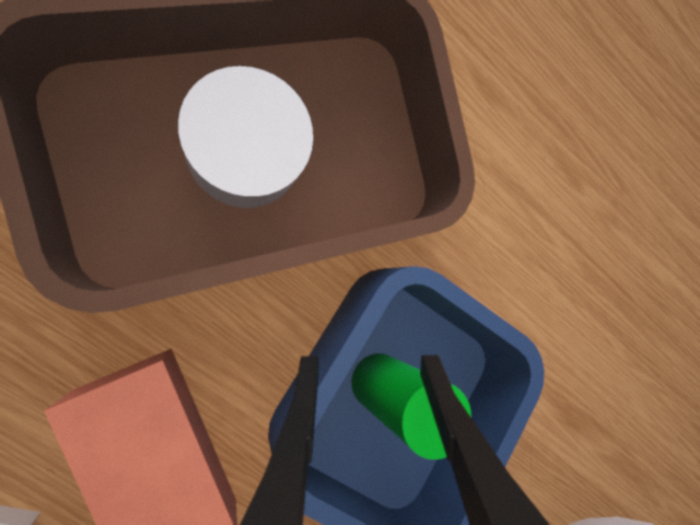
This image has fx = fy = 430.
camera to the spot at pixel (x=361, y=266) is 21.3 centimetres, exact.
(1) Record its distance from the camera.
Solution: 21.3 centimetres
